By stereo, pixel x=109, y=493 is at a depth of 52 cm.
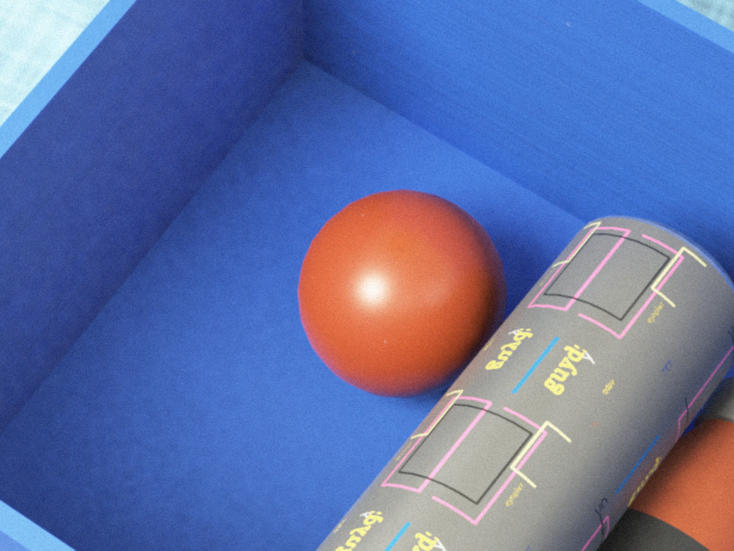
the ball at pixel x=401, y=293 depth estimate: 49 cm
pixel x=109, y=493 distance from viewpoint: 52 cm
